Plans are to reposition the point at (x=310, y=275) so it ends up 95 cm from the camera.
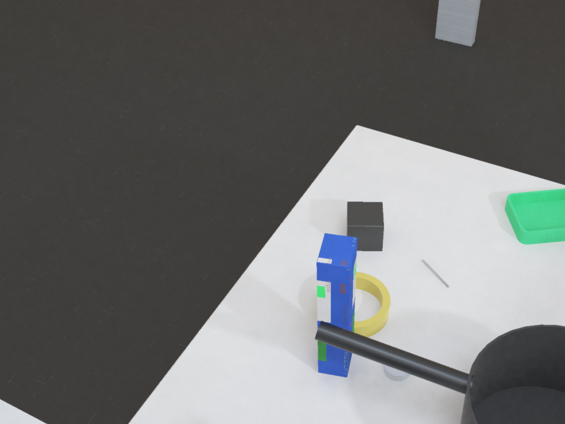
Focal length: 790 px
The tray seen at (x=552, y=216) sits 116 cm from the camera.
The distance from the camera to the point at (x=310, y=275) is 110 cm.
